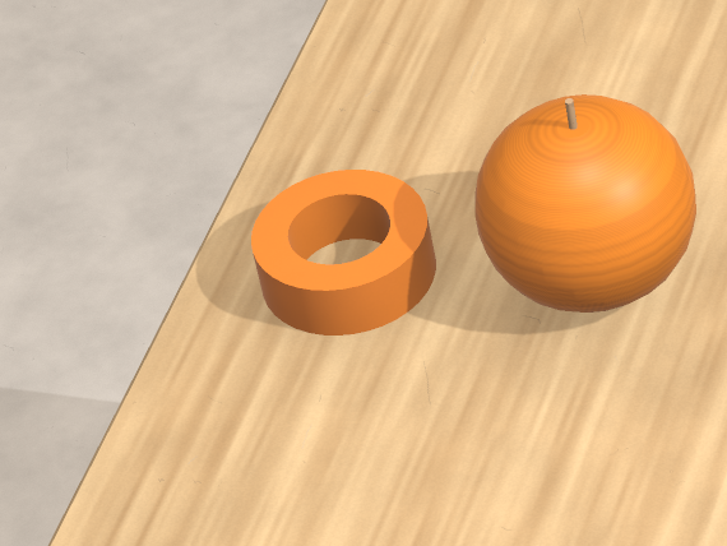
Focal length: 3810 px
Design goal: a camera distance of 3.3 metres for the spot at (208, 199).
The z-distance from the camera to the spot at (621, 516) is 1.093 metres.
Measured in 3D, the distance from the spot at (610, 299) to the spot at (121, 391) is 1.291 metres.
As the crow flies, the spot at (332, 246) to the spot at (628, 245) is 0.118 metres.
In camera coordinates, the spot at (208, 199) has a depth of 2.523 metres.
